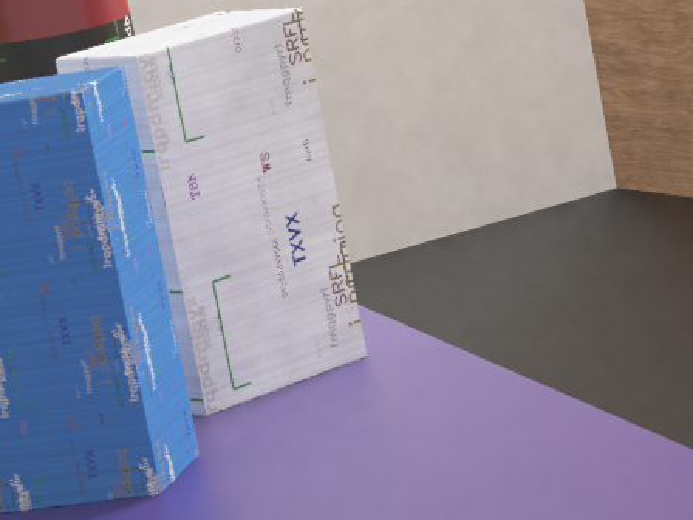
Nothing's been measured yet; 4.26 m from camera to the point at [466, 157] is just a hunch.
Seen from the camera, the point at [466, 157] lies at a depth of 5.94 m.
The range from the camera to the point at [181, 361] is 1.64 m.
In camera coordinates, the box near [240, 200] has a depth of 1.64 m.
